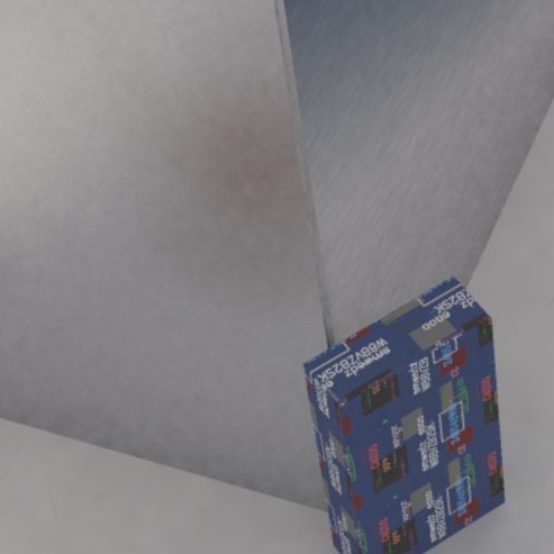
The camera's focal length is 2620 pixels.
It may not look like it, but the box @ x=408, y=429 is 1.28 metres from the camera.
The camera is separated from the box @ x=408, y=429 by 1.28 metres.
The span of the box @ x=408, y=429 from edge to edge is 0.1 metres.
